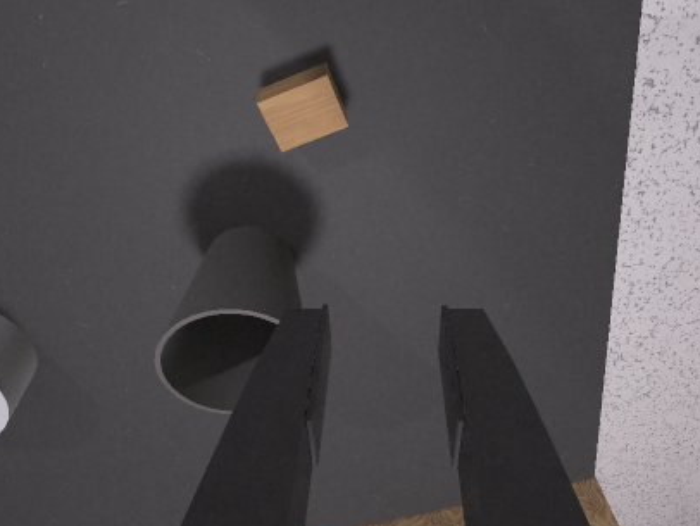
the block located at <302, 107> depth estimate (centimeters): 28.7
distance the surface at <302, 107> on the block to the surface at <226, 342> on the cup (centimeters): 16.2
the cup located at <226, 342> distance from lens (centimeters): 35.2
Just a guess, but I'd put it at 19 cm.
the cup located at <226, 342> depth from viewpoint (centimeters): 35.2
